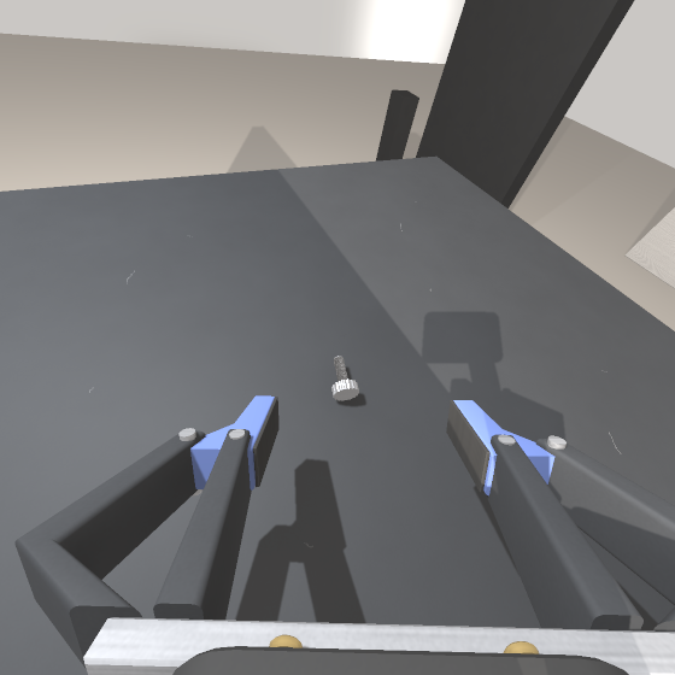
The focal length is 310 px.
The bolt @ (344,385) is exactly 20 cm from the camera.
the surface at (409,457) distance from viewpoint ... 19 cm.
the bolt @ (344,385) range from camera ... 20 cm.
